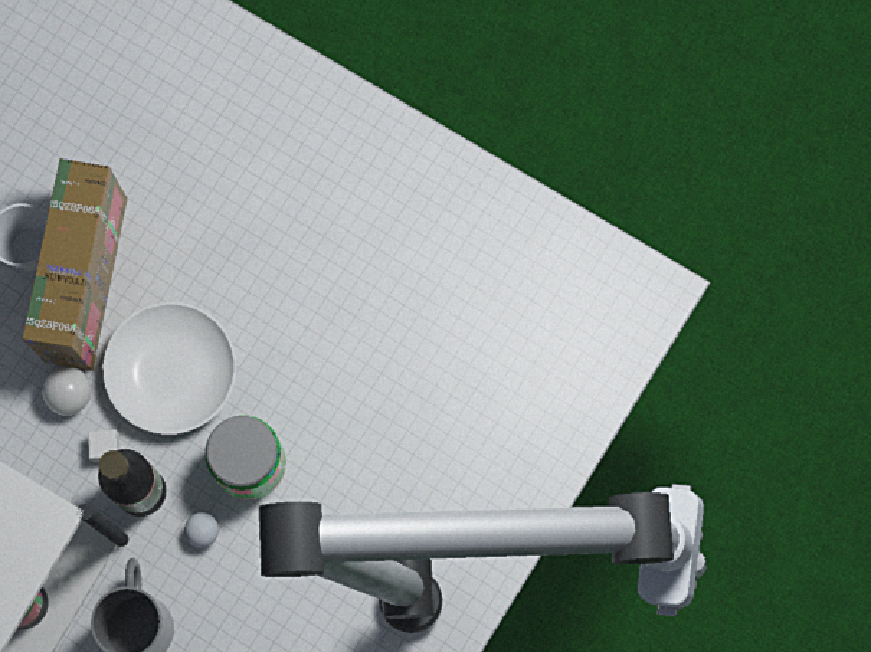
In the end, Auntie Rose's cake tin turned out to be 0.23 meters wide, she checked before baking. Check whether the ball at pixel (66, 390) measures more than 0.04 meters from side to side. Yes.
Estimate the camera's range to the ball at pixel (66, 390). 2.81 meters or so.
